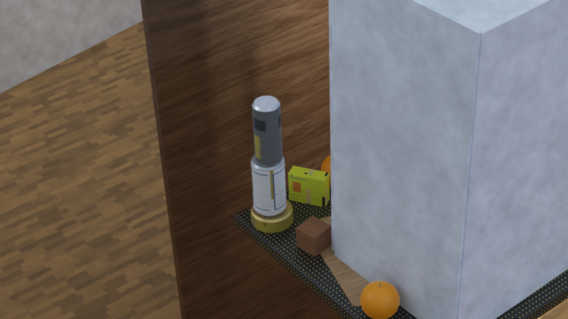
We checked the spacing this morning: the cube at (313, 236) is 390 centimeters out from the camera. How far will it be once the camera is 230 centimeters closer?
160 centimeters

